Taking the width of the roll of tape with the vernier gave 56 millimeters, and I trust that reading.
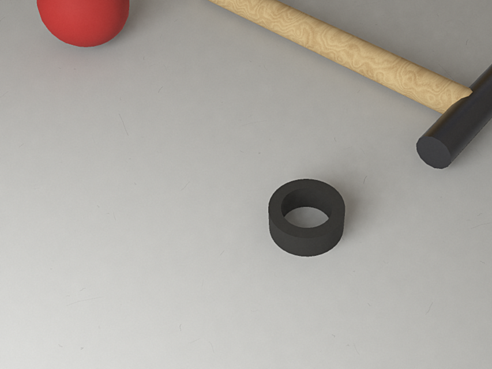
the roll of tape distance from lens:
527 millimeters.
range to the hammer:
601 millimeters.
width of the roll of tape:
56 millimeters.
